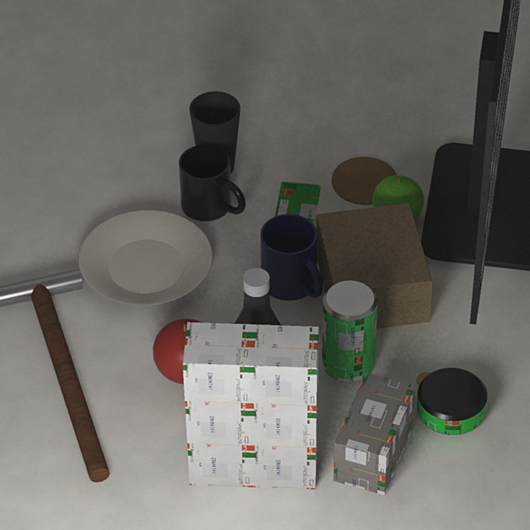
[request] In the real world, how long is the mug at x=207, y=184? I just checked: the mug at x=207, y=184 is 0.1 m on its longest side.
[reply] 0.1 m
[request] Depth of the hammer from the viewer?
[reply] approx. 2.74 m
